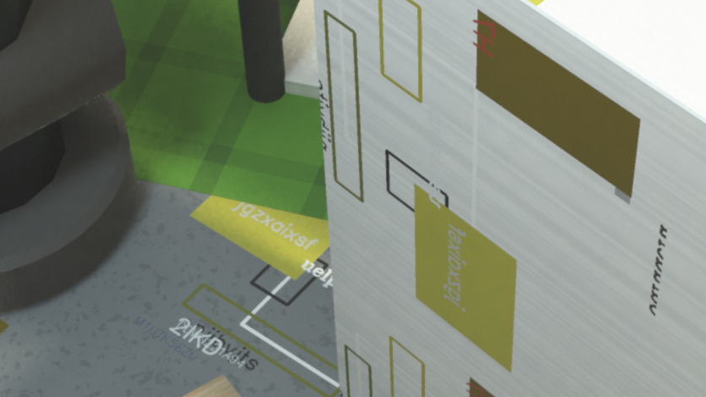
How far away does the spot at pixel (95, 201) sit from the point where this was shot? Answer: 86 centimeters
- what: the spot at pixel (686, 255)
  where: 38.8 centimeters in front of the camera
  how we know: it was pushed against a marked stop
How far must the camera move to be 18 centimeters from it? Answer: 20.8 centimeters
